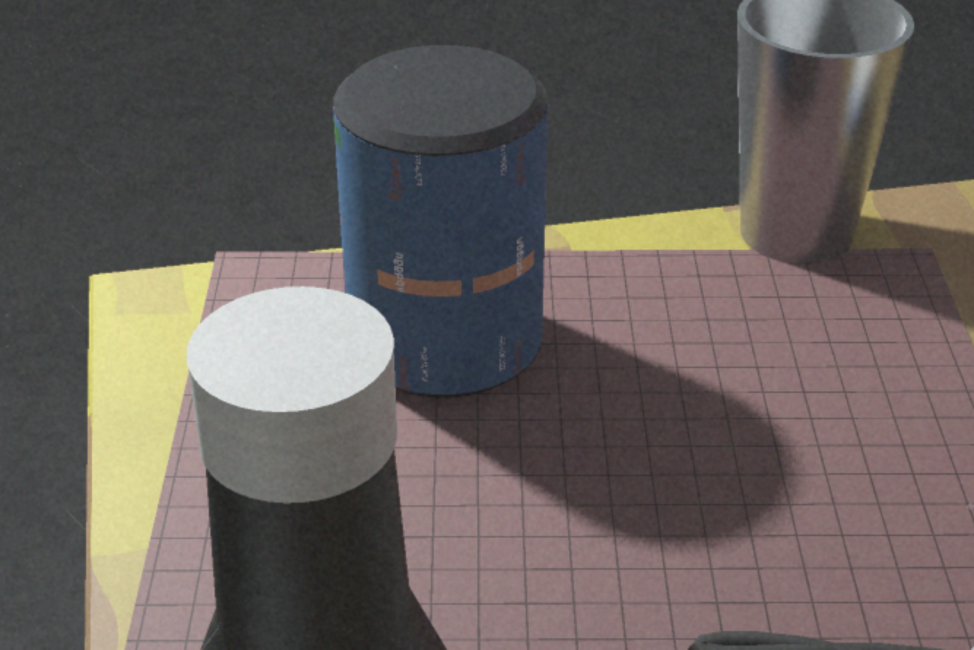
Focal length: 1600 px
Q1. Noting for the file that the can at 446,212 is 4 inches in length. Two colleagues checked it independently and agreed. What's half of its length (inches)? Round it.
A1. That would be 2 inches.

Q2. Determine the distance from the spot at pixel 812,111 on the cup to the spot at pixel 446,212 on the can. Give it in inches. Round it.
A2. Straight line: 5 inches.

